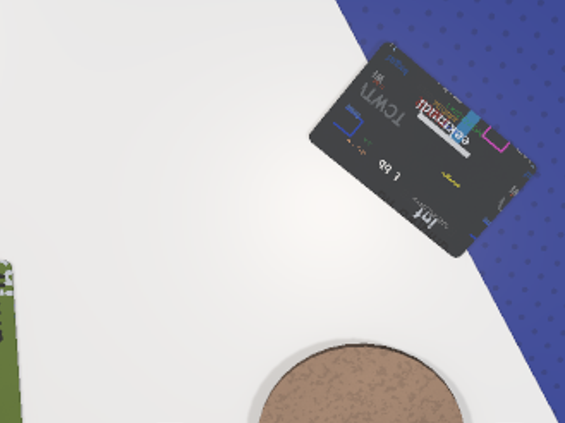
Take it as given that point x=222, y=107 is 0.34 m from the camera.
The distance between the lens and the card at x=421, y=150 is 0.337 m.
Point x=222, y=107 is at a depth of 0.34 m.
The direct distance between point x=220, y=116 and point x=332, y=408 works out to 0.144 m.
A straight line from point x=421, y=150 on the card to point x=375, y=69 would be 0.04 m long.
